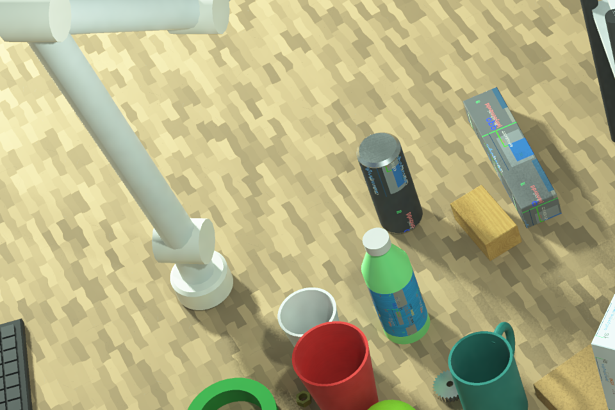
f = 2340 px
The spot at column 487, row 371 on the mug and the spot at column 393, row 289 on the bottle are 0.14 metres apart.
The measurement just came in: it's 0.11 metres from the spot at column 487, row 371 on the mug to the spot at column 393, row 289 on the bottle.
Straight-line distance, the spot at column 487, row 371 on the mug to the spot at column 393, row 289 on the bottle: 0.11 metres.
